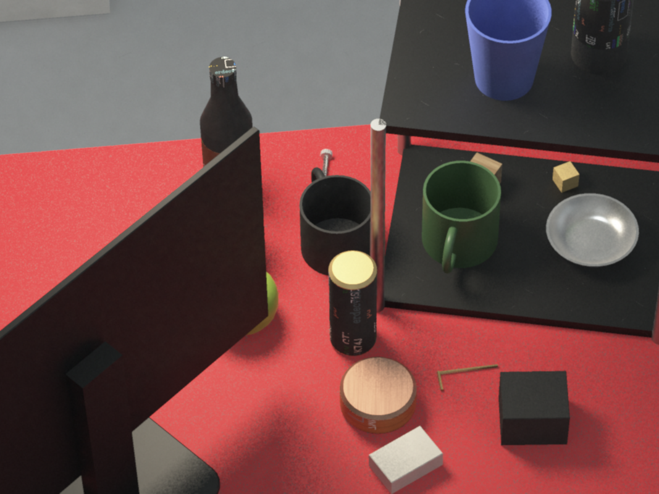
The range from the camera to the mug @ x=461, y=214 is 3.17 m.
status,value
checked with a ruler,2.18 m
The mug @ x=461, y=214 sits 2.18 m from the camera.
